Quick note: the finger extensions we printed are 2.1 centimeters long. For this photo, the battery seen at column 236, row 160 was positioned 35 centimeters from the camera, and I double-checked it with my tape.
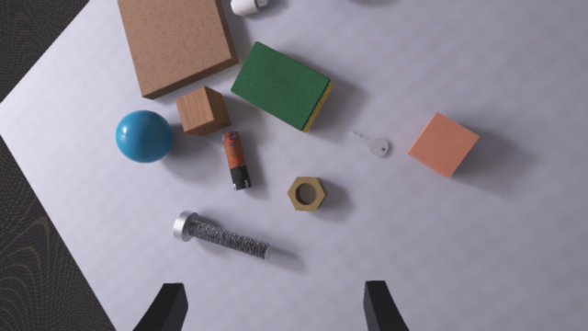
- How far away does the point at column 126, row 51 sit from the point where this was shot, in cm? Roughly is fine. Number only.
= 41
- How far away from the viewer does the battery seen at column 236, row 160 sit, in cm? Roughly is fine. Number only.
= 35
